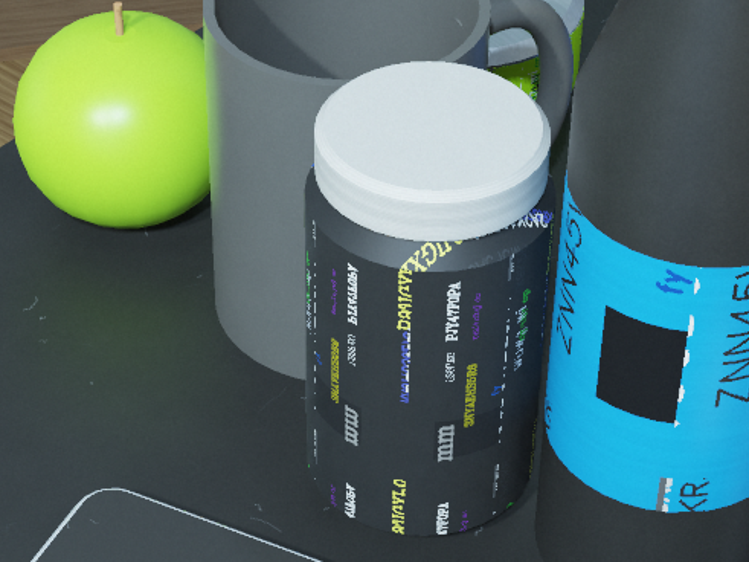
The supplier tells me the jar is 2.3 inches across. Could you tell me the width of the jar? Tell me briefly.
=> 2.3 inches wide.
